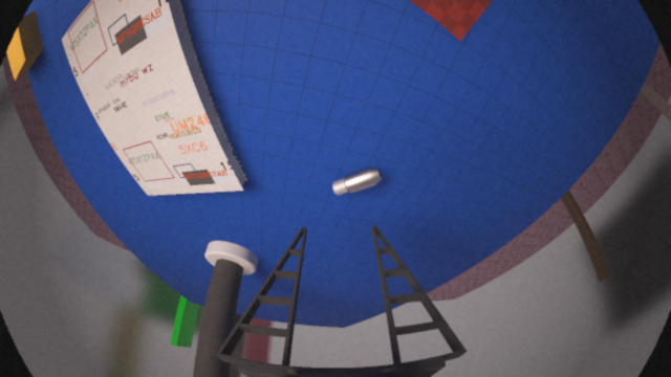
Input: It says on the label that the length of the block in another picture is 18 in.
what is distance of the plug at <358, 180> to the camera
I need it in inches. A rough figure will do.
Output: 7 in
